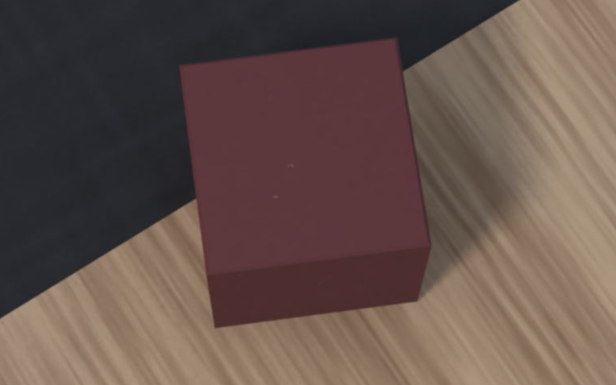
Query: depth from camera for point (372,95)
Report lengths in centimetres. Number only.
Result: 34.7
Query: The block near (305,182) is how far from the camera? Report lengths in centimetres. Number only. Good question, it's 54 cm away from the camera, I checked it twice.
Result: 54
